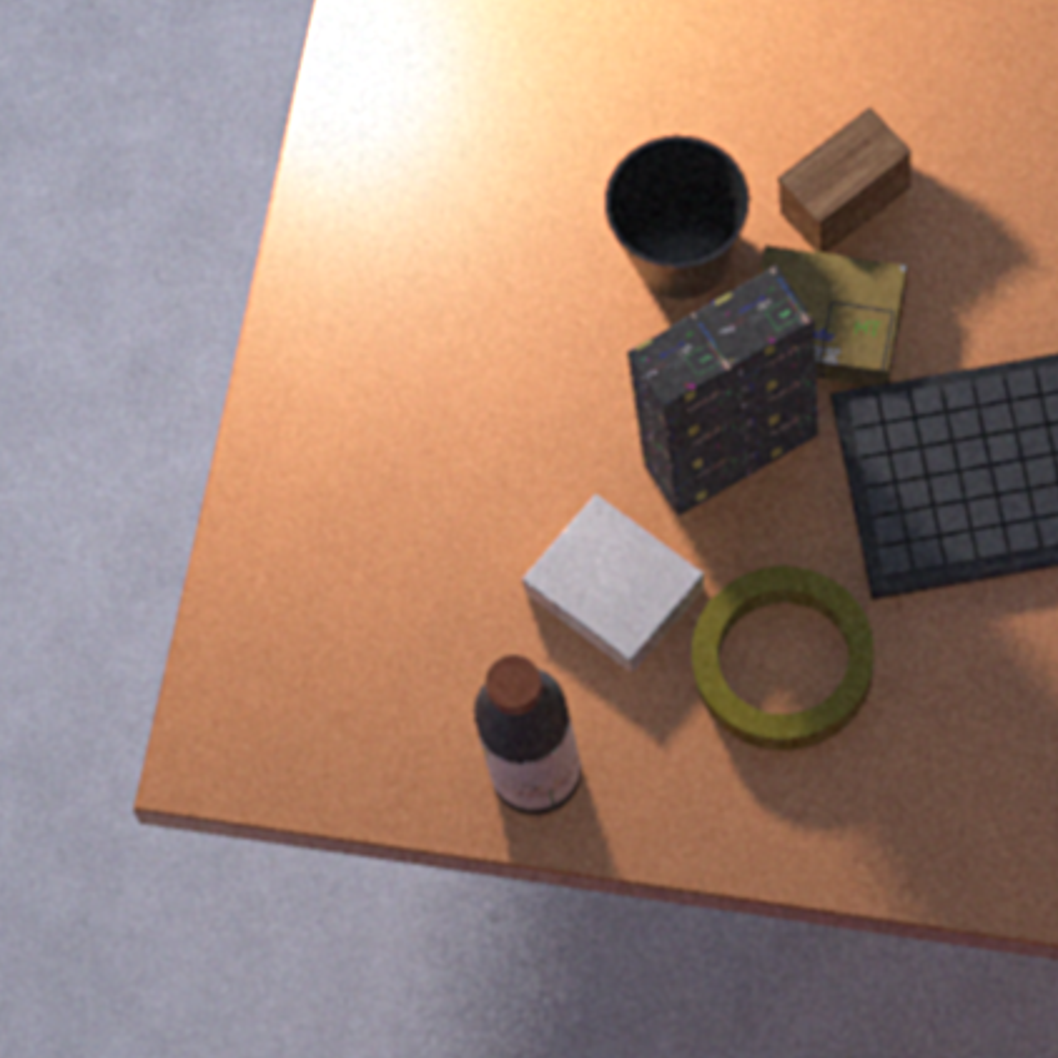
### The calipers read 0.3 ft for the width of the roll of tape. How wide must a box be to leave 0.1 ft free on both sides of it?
0.5 ft

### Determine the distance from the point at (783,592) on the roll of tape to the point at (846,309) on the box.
around 0.5 ft

